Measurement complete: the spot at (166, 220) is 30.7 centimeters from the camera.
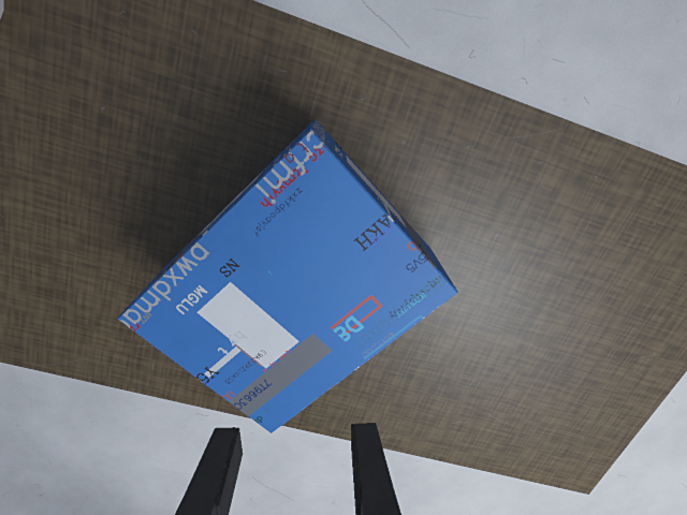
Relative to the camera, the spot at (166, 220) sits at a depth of 30.7 centimeters.
